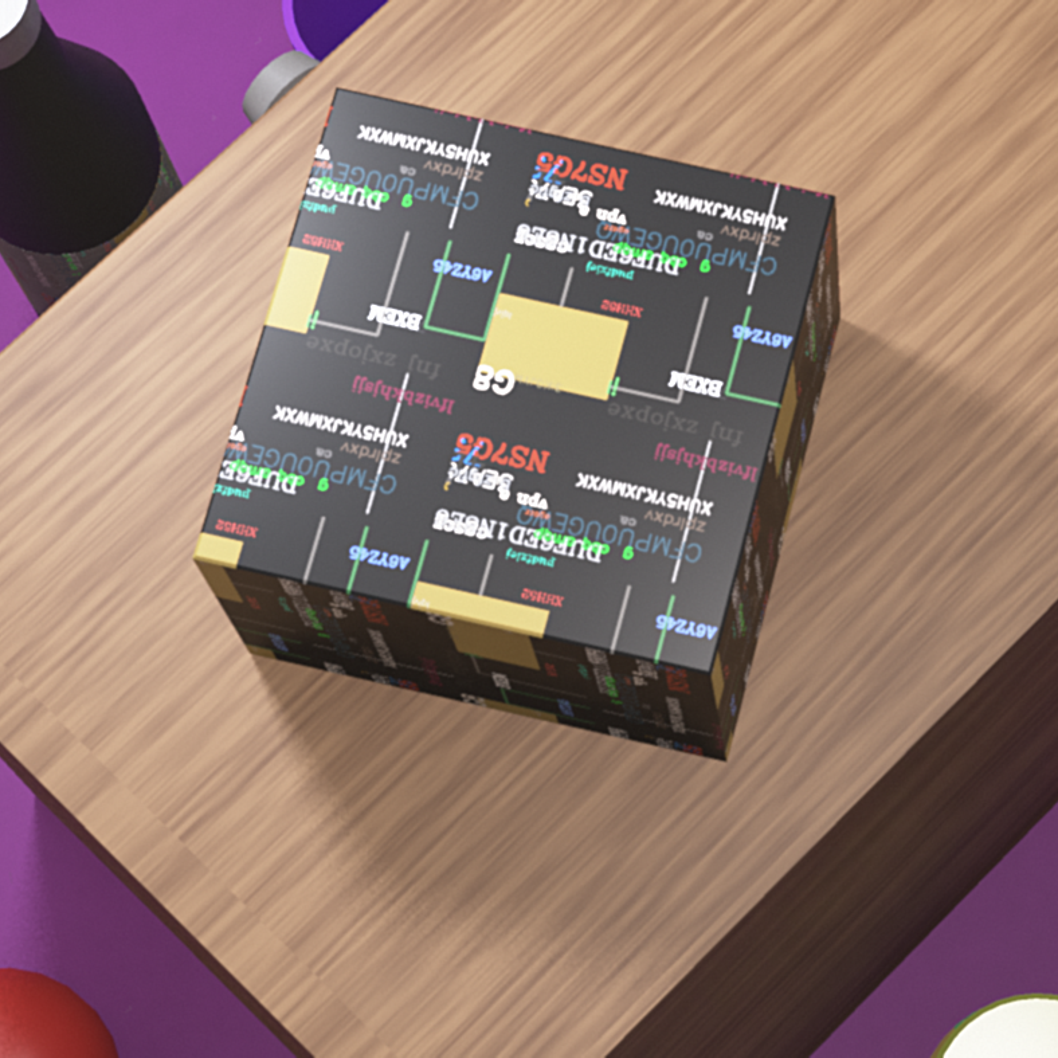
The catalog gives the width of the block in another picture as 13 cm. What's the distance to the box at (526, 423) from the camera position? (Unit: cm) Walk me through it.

True size ≈ 13.7 cm
Endpoints: (254, 359), (797, 482)
Size in the image = sqrt((797 - 254)^2 + (482 - 359)^2) = 557 px
Focal length ≈ 3770 px
Depth = focal length * true size / size in the image = 3770 * 13.7 / 557 = 92.7 cm
